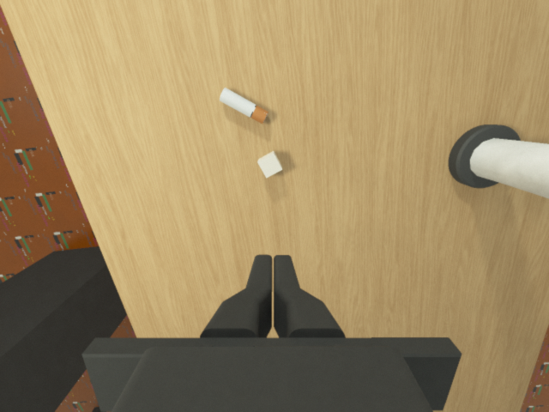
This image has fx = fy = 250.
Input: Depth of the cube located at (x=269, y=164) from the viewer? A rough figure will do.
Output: The cube located at (x=269, y=164) is at a depth of 35cm.
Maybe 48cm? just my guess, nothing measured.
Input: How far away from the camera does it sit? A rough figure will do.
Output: The camera is separated from the cube located at (x=269, y=164) by 35cm.
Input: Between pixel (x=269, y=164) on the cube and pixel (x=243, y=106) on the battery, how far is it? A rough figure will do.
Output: From pixel (x=243, y=106) on the battery to pixel (x=269, y=164) on the cube it is 8cm.
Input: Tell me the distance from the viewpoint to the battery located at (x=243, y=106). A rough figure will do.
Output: Along the camera's viewing axis, the battery located at (x=243, y=106) is 33cm out.
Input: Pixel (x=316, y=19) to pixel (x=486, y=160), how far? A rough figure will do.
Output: Measured point to point, pixel (x=316, y=19) and pixel (x=486, y=160) are 29cm apart.
